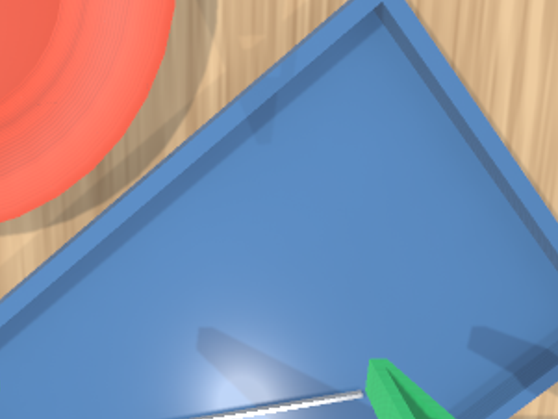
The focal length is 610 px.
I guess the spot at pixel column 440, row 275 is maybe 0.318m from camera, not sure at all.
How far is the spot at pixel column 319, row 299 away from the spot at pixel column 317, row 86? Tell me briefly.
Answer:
Straight line: 0.075m.
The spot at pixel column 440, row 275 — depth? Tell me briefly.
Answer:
0.233m or so.
